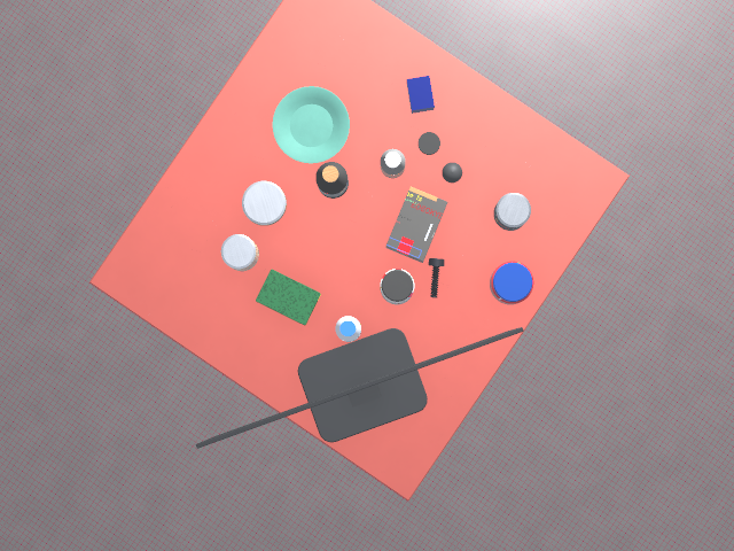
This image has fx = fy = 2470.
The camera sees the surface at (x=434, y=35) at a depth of 18.4 ft.
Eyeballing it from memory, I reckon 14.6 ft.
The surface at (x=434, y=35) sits 18.4 ft from the camera.
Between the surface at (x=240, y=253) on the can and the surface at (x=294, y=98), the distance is 1.1 ft.
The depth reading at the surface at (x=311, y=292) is 15.6 ft.
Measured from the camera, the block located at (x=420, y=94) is 15.5 ft away.
